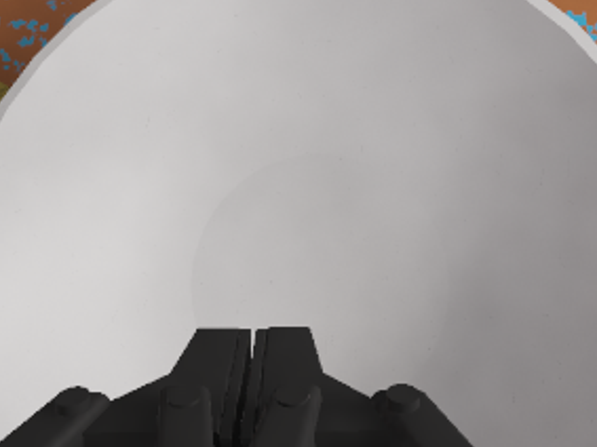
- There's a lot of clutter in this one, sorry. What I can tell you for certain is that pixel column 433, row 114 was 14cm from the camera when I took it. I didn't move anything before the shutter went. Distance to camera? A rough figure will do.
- The camera is 14cm from pixel column 433, row 114.
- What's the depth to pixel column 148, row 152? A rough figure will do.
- The depth is 15cm.
